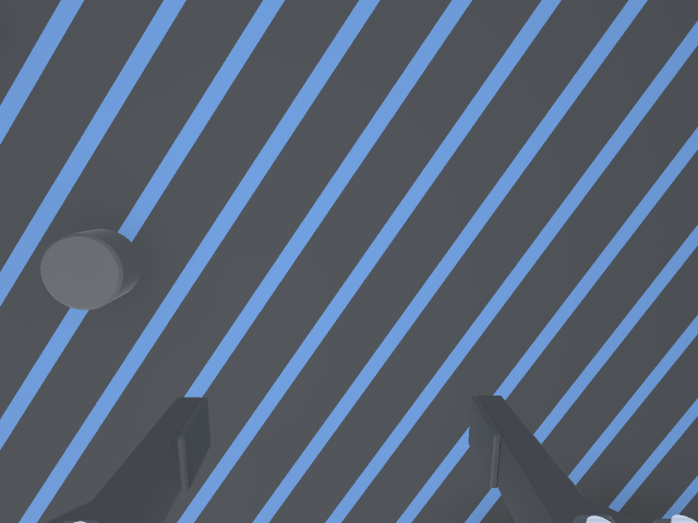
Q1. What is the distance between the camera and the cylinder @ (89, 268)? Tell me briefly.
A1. 0.171 m.

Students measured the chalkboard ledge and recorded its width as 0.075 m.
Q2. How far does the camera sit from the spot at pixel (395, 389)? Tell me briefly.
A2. 0.213 m or so.

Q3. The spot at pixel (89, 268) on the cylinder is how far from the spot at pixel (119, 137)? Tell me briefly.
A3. About 0.058 m apart.

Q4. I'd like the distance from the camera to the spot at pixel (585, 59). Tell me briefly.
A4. Depth: 0.193 m.

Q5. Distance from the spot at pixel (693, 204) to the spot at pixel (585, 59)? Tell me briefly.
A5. About 0.091 m, straight-line.

